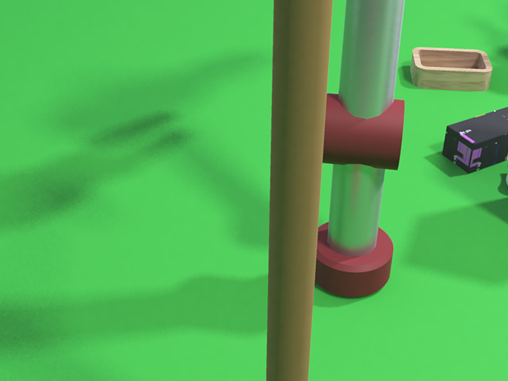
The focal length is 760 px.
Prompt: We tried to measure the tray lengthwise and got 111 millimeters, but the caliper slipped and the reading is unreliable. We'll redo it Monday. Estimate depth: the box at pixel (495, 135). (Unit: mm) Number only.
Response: 805

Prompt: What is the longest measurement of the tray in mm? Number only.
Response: 101

